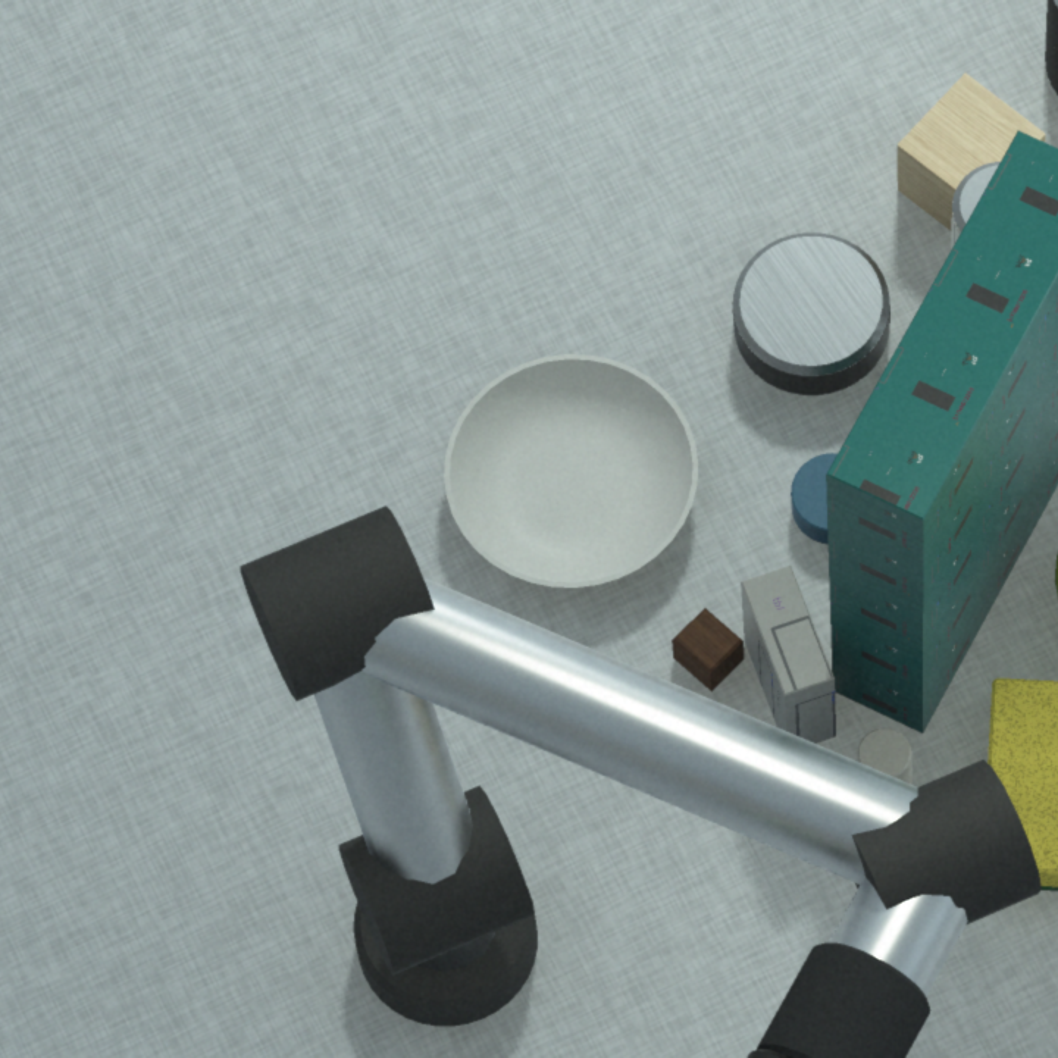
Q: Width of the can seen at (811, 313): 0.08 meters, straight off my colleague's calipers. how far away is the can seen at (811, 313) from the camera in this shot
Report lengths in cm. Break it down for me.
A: Actual size = 8.0 cm, as given
Endpoints: (733, 313), (889, 313)
Size in pixels = 889 - 733 = 156 px
Focal length ≈ 6980 px
Depth = focal length × actual size / size in pixels = 6980 × 8.0 / 156 = 357.9 cm
